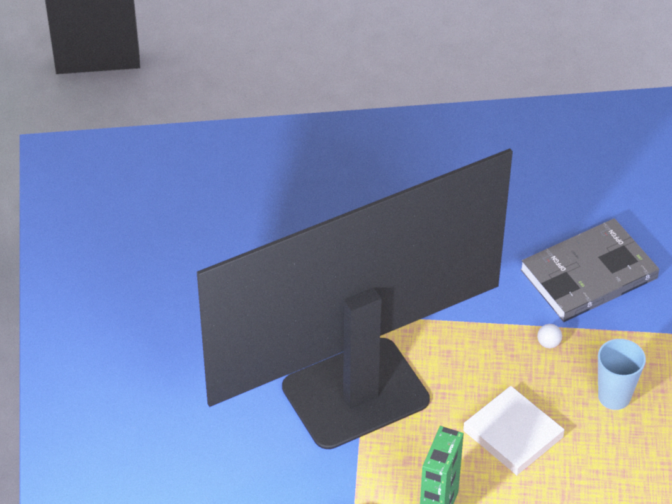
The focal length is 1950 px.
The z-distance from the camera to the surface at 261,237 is 12 ft.
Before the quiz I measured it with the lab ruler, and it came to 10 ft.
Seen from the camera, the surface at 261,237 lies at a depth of 10 ft.
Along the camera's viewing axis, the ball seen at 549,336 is 9 ft out.
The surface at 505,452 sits 9 ft from the camera.
